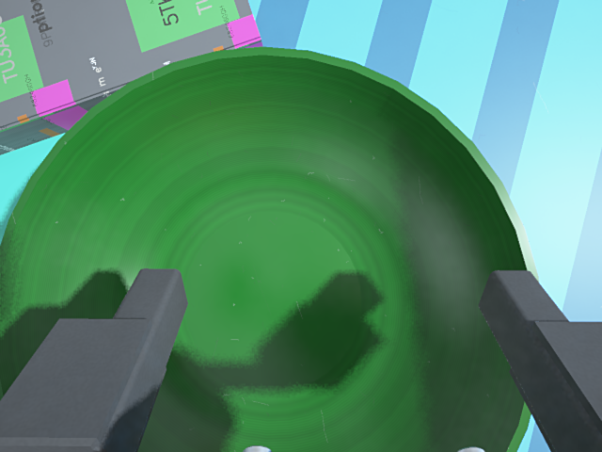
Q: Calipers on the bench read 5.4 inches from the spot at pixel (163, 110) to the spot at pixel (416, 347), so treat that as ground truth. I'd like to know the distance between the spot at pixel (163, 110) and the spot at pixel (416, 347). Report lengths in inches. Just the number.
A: 5.4
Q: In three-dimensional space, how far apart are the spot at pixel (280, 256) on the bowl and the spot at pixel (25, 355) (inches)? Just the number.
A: 4
